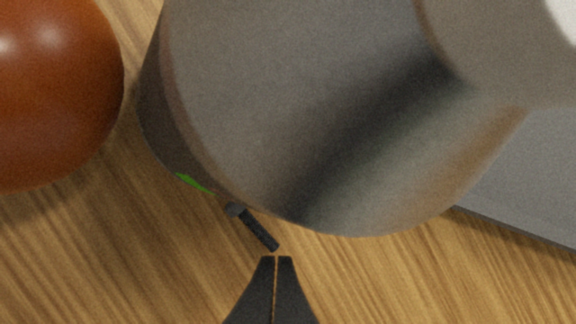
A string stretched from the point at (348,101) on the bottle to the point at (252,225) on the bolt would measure 137 millimeters.
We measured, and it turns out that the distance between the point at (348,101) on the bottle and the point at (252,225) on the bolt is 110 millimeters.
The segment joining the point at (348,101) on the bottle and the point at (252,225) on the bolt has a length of 110 millimeters.
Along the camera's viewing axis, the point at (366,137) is 52 millimeters out.
